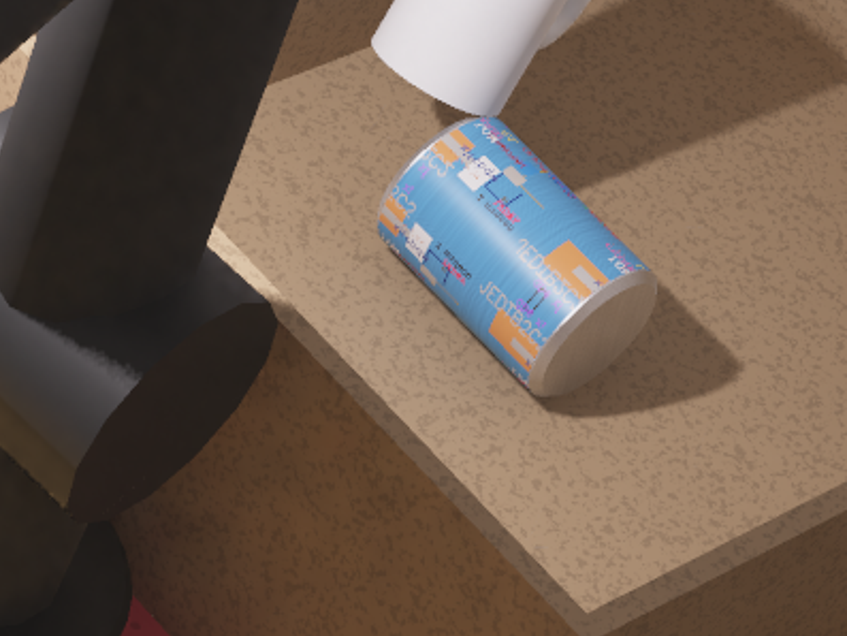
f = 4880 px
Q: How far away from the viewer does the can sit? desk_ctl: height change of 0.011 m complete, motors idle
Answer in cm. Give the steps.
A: Actual size ~ 12.4 cm
Endpoints: (414, 154), (615, 355)
Size in the image = sqrt((615 - 414)**2 + (355 - 154)**2) = 284 px
Depth = focal length * actual size / size in the image = 4880 * 12.4 / 284 = 213.1 cm
